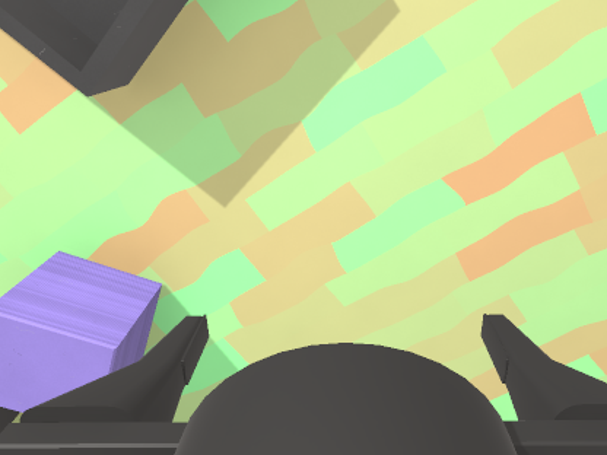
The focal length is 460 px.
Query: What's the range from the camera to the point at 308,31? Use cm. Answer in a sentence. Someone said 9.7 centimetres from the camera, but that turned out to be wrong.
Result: The distance from the camera to the point at 308,31 is 19.9 centimeters.
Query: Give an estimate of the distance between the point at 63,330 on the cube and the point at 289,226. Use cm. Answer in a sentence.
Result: The vector from the point at 63,330 on the cube to the point at 289,226 has a length of 10.9 centimeters.
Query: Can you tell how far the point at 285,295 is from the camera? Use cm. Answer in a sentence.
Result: The z-distance from the camera to the point at 285,295 is 25.5 centimeters.
